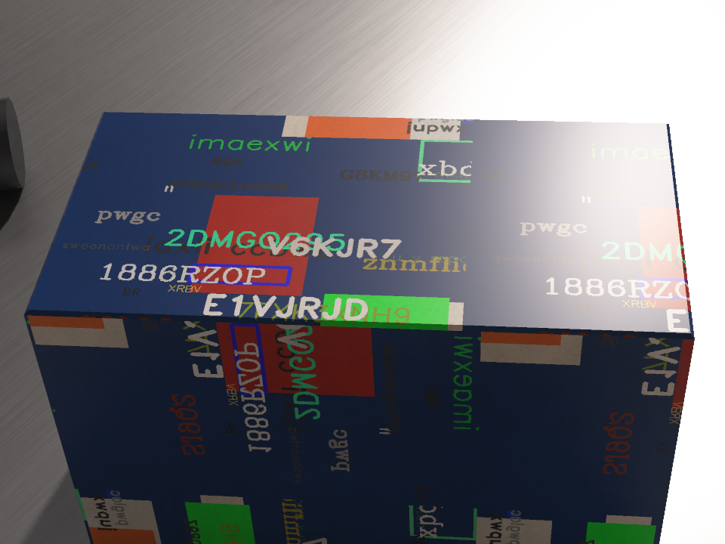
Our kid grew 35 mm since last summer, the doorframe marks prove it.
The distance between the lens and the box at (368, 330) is 258 mm.
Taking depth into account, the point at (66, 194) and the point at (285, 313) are 170 mm apart.
